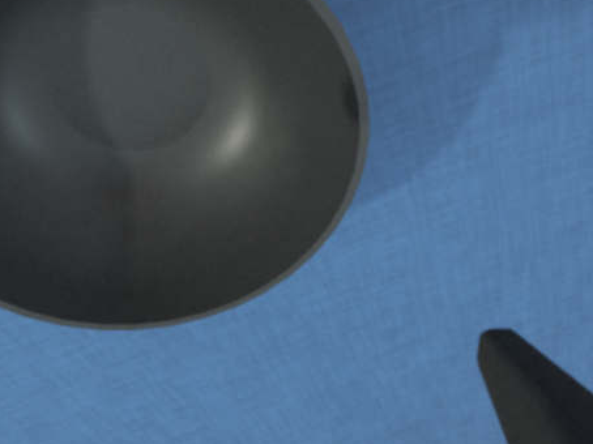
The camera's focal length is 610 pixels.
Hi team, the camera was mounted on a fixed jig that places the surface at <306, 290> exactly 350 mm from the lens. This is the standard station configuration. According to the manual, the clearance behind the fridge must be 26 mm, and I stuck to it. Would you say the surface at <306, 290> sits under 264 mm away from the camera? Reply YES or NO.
NO
